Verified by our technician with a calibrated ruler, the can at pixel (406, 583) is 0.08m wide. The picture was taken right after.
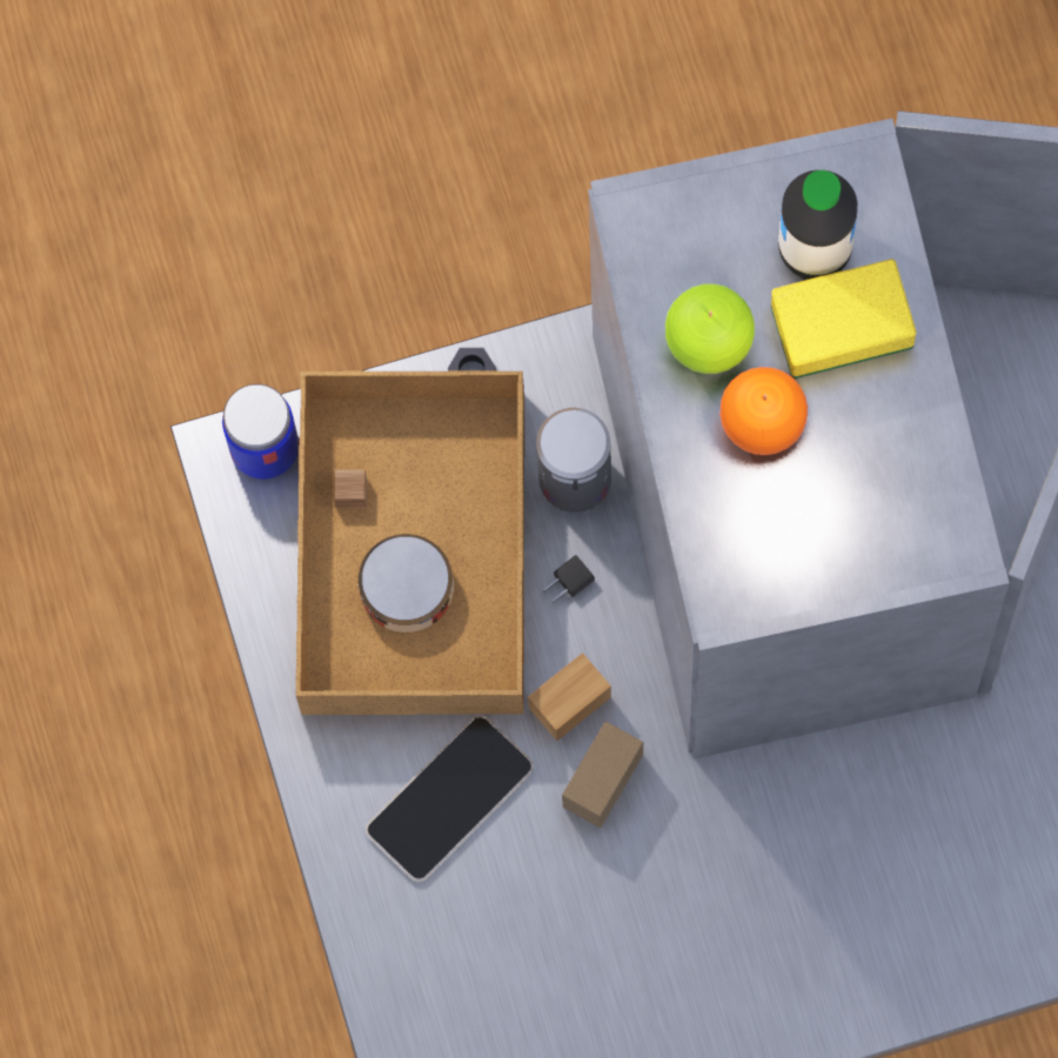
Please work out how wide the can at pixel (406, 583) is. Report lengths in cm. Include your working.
Real size: about 8.0 cm, as given
No estimate is needed, so the answer is 8.0 cm.
